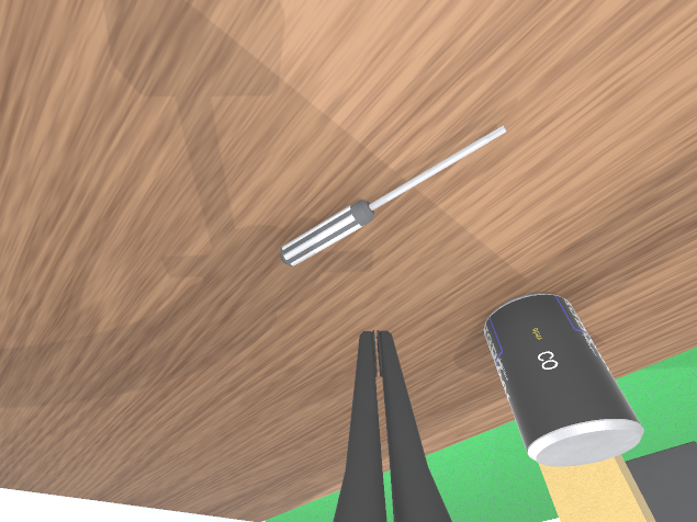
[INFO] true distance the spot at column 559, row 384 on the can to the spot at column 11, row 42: 353 mm.
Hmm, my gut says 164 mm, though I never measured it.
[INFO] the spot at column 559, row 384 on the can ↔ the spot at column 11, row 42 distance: 353 mm.
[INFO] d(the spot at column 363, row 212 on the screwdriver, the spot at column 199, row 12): 125 mm.
